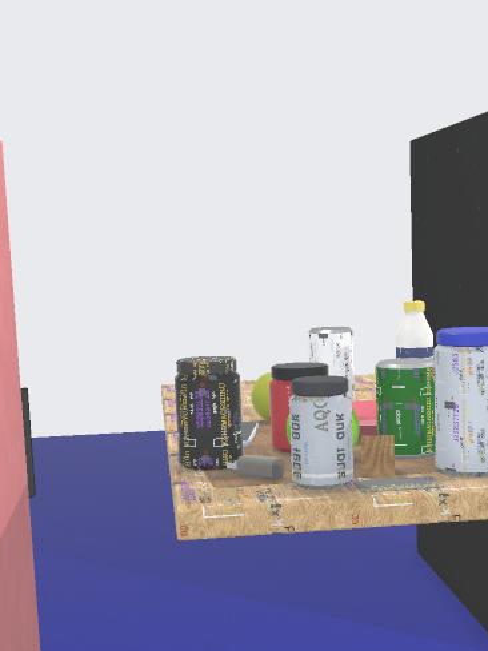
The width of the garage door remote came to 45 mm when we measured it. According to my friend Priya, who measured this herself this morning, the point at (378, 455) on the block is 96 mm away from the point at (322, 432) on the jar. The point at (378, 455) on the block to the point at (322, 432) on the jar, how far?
96 mm.

